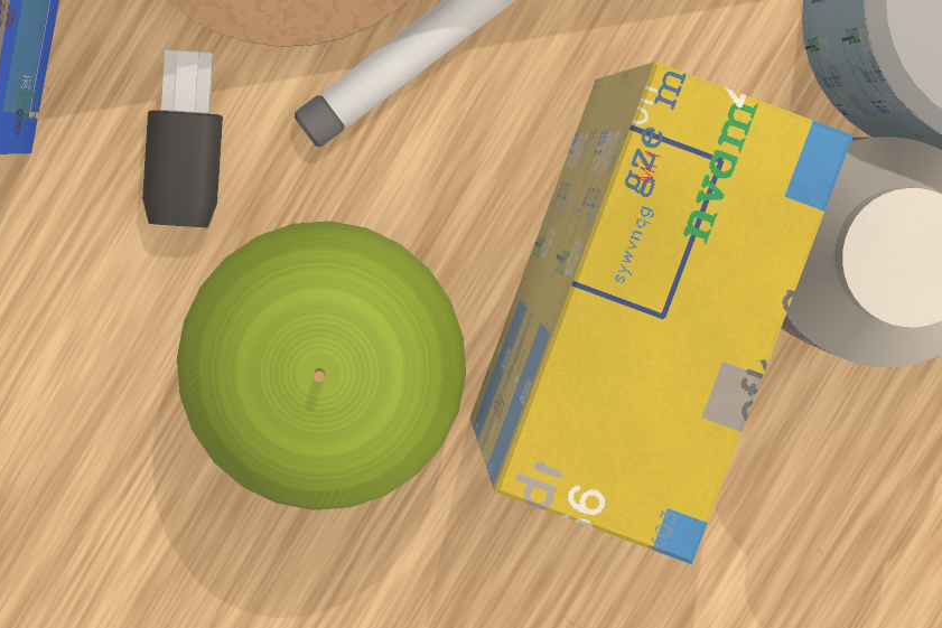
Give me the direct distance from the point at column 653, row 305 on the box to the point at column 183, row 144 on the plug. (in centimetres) 20.6
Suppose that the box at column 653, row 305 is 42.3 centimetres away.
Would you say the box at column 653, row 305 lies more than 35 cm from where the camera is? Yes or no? yes
